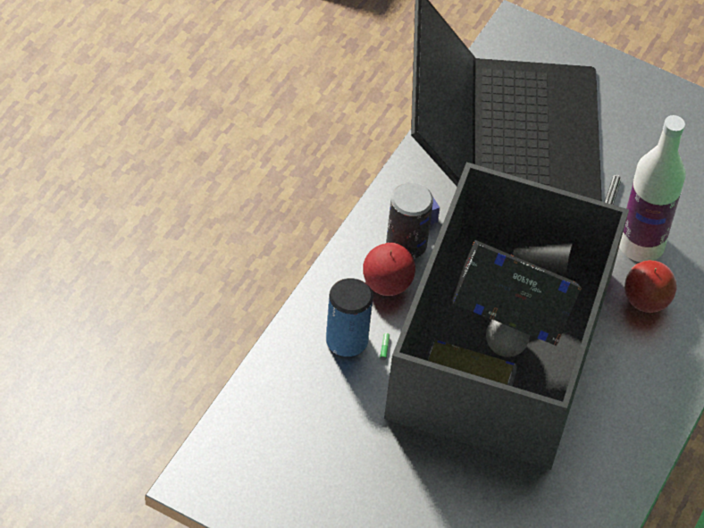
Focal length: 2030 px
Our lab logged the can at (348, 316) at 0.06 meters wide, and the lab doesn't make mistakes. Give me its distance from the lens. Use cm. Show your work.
Physical span ≈ 6.0 cm (your figure)
Endpoints: (327, 315), (370, 319)
Span in the image = √((370 − 327)² + (319 − 315)²) = 43 px
Distance from the camera = focal length × physical span / span in the image = 2030 × 6.0 / 43 = 283.3 cm
